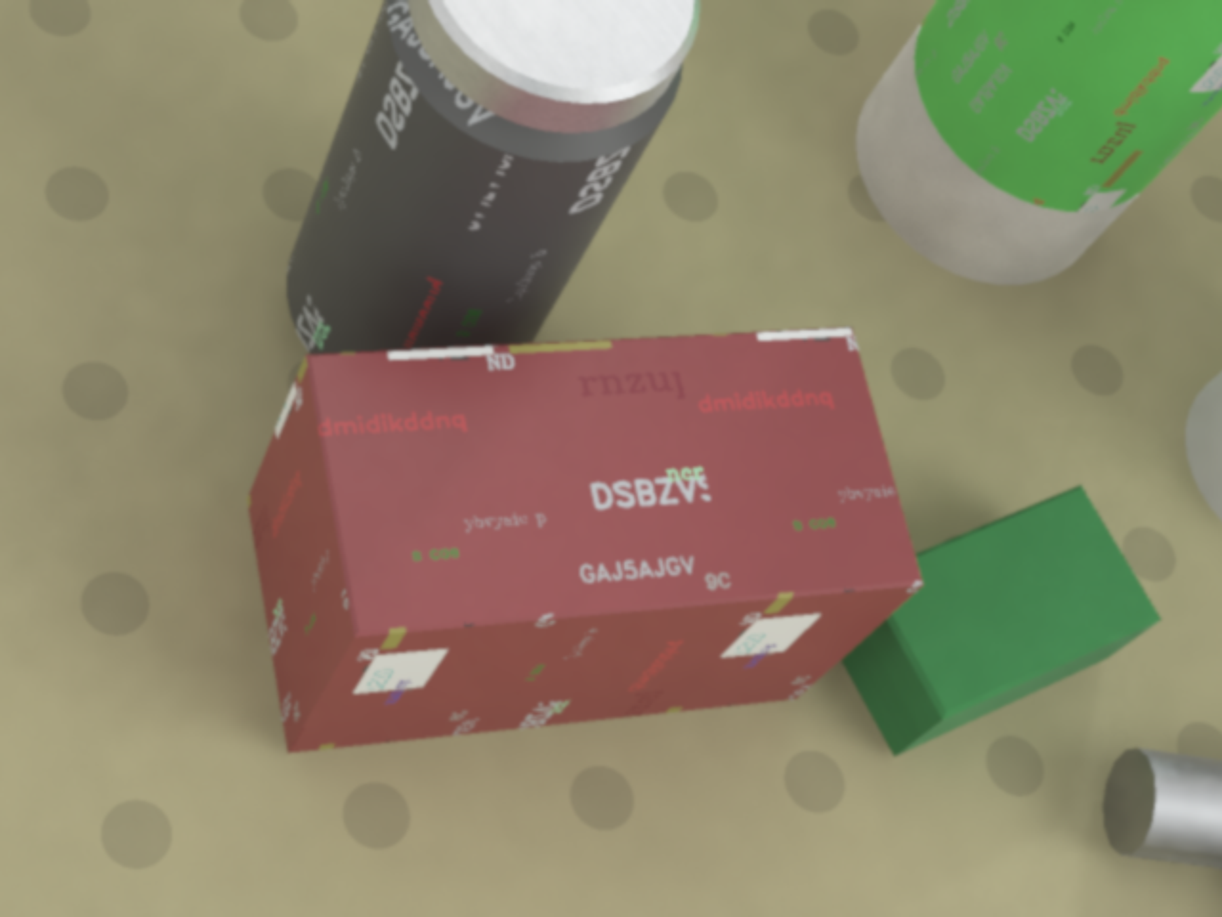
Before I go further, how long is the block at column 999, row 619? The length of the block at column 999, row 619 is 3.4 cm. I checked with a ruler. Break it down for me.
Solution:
Real span ≈ 3.4 cm (given)
No estimate is needed, so the answer is 3.4 cm.
